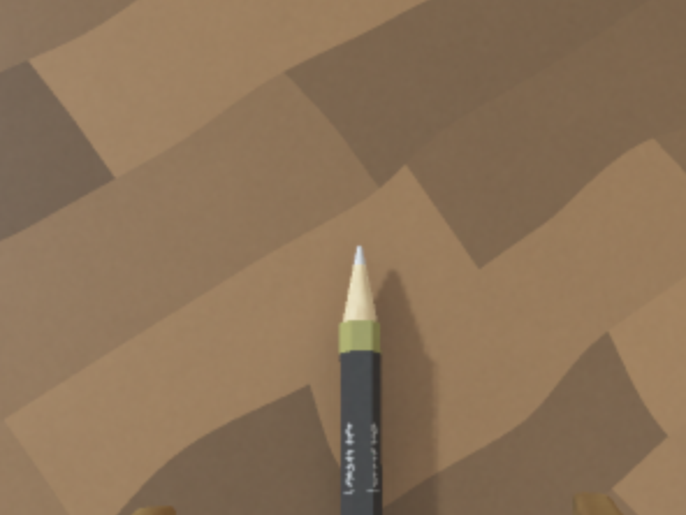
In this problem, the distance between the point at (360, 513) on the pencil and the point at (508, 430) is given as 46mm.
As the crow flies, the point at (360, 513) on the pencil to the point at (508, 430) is 46mm.
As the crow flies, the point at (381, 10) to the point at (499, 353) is 102mm.
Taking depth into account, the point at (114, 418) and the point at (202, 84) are 91mm apart.
